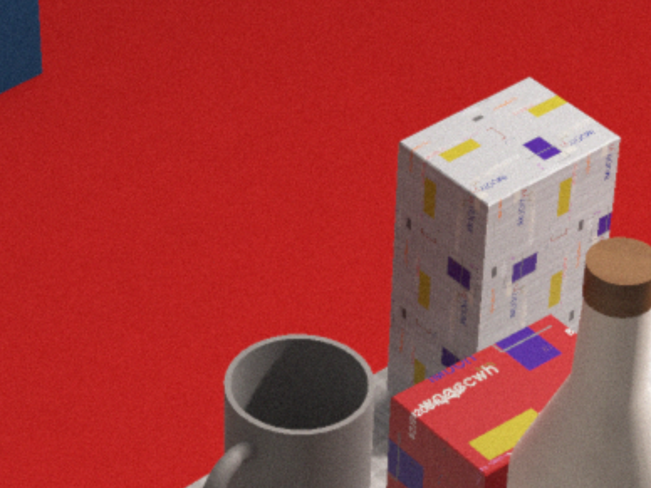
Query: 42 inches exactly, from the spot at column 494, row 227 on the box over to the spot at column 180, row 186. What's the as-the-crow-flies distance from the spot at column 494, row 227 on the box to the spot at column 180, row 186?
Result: 42 inches
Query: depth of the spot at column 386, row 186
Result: 87.6 inches
